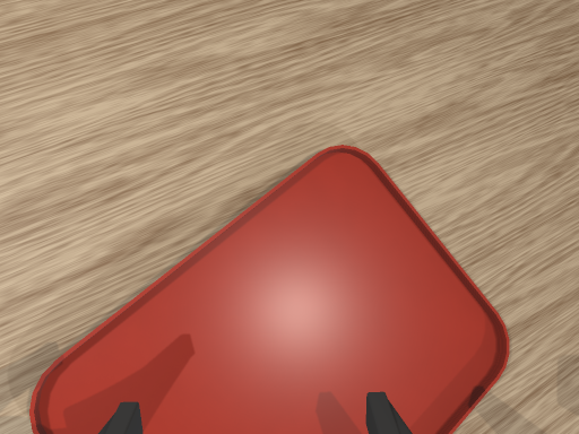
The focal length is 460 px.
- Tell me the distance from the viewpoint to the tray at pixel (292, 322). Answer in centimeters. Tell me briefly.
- In camera coordinates, the tray at pixel (292, 322) has a depth of 32.4 cm.
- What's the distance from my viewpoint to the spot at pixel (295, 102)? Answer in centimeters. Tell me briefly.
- The spot at pixel (295, 102) has a depth from the camera of 35.5 cm.
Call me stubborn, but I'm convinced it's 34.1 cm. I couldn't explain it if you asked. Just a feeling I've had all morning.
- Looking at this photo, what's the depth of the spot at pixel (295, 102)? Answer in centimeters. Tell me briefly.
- The z-distance from the camera to the spot at pixel (295, 102) is 35.5 cm.
